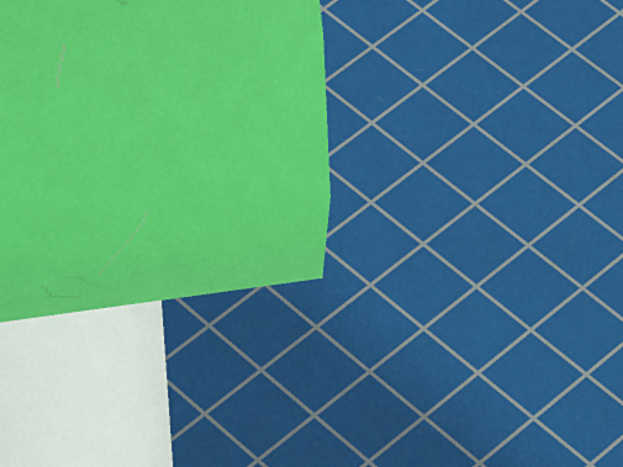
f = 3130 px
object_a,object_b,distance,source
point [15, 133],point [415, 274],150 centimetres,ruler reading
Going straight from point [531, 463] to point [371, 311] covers 13.7 centimetres.
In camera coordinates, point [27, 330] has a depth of 36.3 centimetres.
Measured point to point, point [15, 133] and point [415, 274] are 150 centimetres apart.
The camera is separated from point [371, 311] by 179.7 centimetres.
